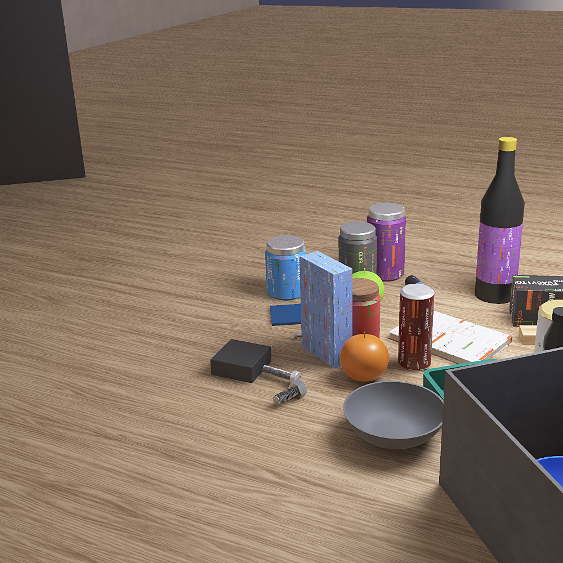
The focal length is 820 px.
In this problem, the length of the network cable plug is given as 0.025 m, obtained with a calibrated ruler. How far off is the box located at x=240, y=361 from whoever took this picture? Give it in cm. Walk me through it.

True span ≈ 8.2 cm
Opposite edges: (214, 356), (264, 365)
Span in pixels = √((264 - 214)² + (365 - 356)²) = 51 px
Depth = focal length · true span / span in pixels = 820 · 8.2 / 51 = 131.8 cm
